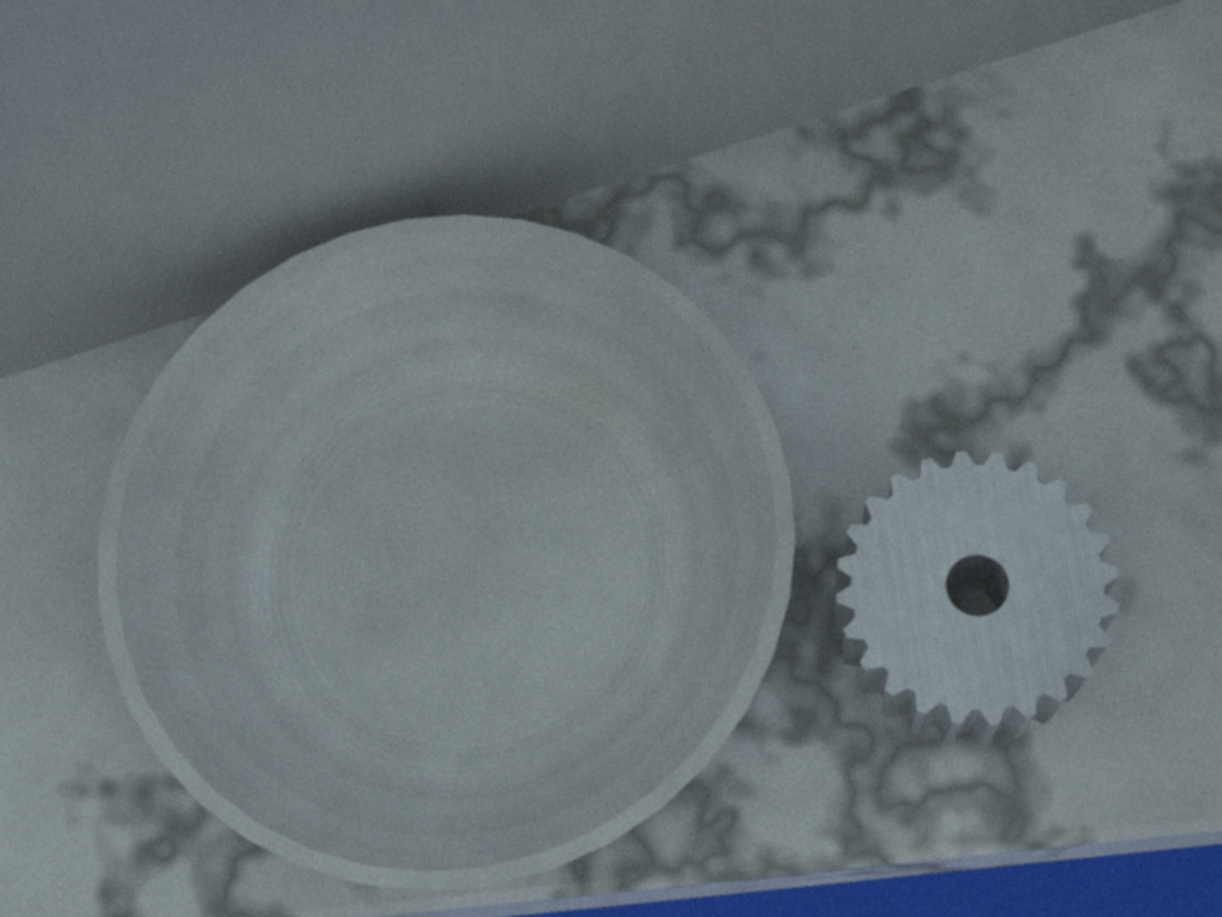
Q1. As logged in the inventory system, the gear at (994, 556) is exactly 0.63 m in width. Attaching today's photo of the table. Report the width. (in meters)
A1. It looks closer to 0.045 m, so I'd double-check that 0.63 m.

